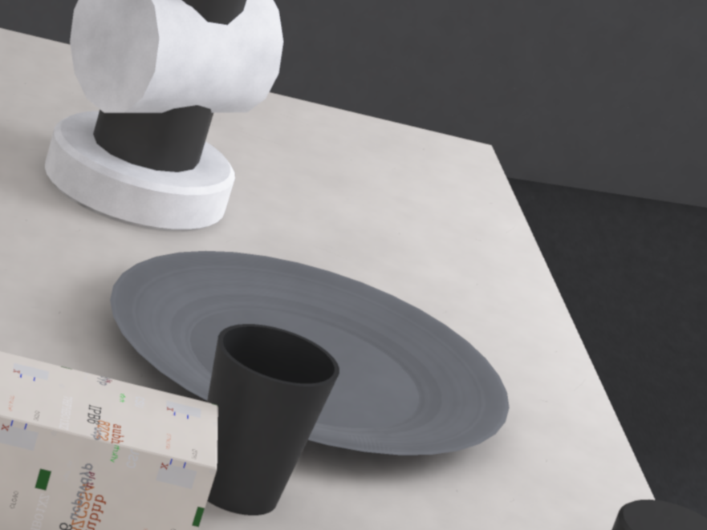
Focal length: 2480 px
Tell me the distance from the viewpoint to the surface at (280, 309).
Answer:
1.67m
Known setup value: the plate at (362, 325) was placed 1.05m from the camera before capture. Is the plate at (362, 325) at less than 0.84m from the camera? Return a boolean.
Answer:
False
